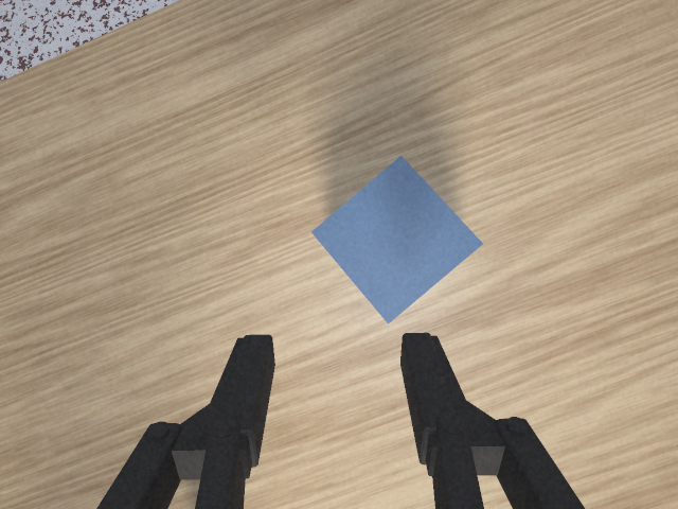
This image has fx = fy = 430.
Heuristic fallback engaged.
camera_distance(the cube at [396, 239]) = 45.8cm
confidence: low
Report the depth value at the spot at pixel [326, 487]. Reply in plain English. It's roughly 20.8cm from the lens.
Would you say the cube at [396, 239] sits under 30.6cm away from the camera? Yes
